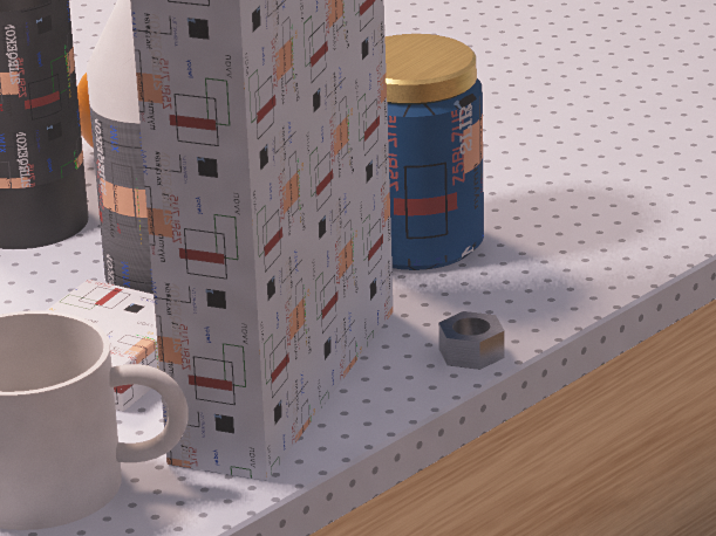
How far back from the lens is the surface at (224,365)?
1.32 m
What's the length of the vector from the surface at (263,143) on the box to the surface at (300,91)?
0.05 m
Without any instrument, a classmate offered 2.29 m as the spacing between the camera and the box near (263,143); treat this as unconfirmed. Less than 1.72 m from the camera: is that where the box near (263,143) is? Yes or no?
Yes
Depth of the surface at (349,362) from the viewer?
1.44 m
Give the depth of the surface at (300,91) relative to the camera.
1.31 m
